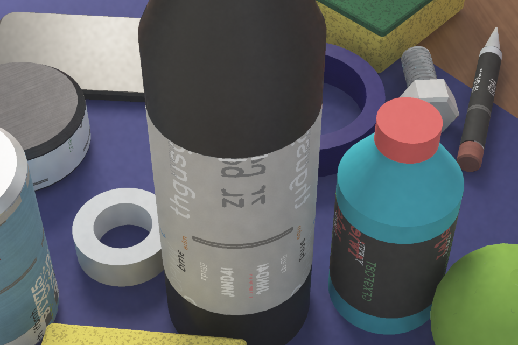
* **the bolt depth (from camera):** 61 cm
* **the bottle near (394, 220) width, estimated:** 6 cm
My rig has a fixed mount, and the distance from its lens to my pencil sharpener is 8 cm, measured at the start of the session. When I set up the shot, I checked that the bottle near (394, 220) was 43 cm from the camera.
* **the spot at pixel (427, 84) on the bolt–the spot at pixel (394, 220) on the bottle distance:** 16 cm
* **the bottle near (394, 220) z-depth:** 43 cm
